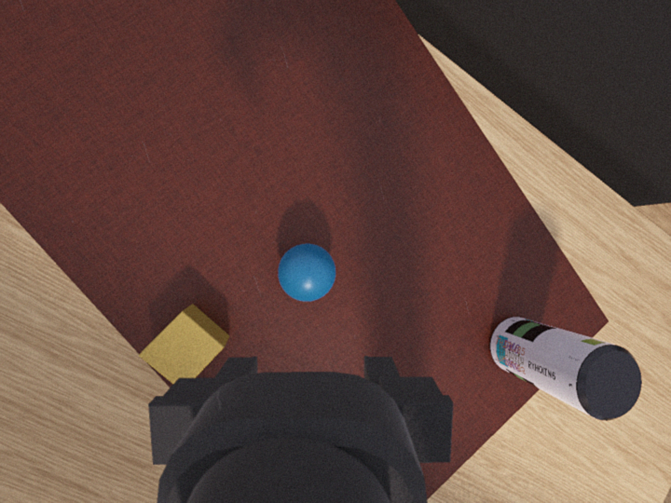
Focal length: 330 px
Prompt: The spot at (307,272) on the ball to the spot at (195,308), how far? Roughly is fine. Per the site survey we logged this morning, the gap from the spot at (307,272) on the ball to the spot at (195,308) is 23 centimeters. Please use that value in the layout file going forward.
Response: 23 centimeters

